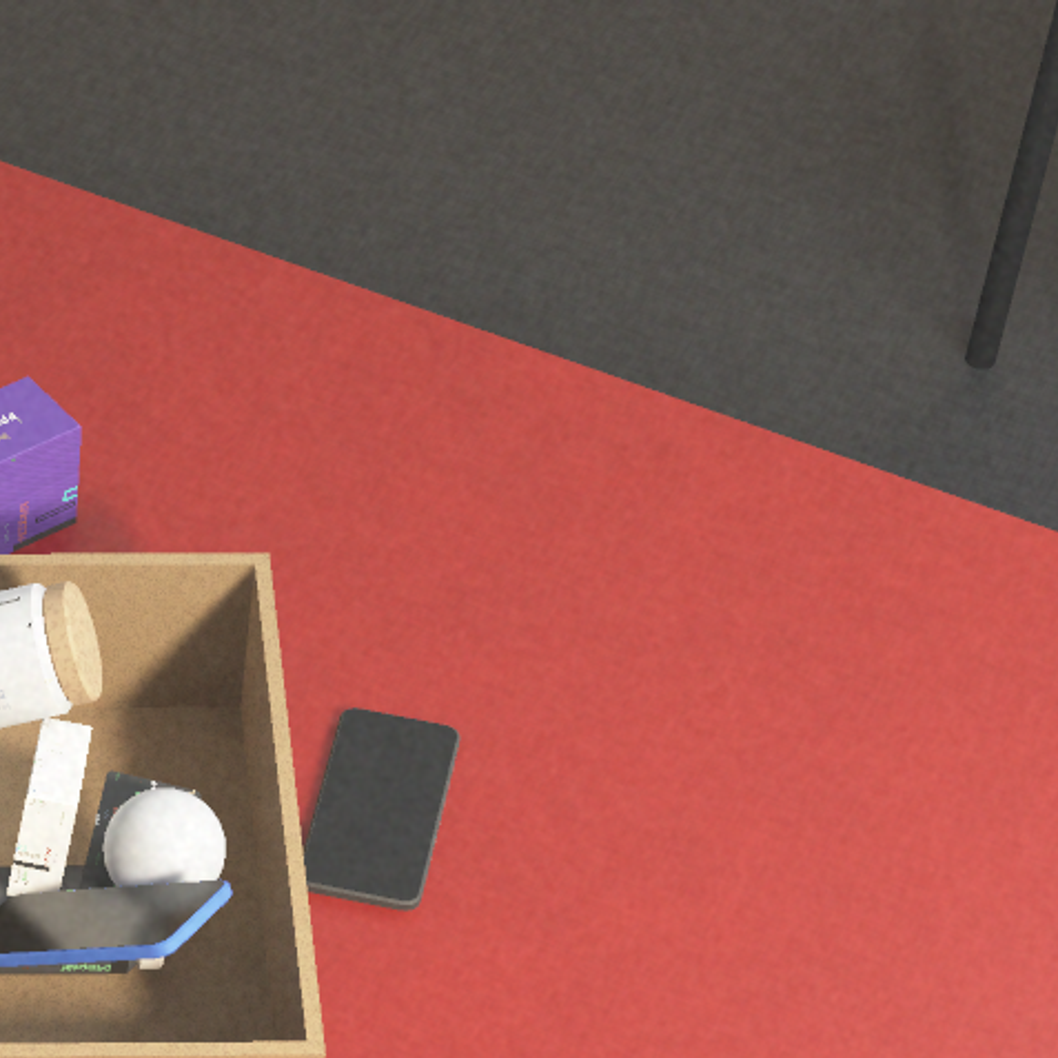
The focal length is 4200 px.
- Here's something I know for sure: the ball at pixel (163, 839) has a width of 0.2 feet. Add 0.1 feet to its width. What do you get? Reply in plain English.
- It works out to 0.3 feet.
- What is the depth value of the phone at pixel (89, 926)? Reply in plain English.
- That's 7.2 feet.
